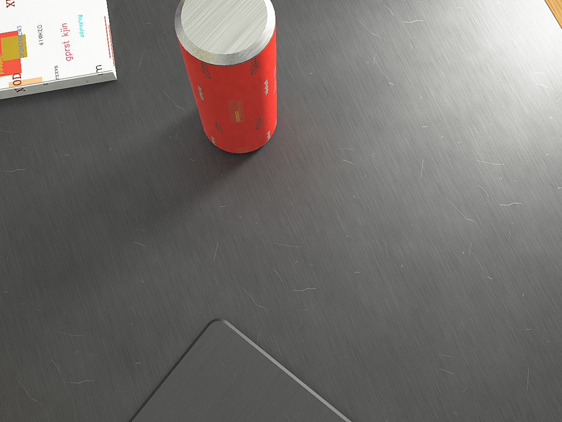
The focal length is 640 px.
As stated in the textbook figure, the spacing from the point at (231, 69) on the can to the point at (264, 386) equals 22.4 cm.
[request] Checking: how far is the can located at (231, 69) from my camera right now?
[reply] 38.4 cm.
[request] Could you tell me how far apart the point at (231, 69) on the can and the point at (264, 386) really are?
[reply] 22.4 cm.
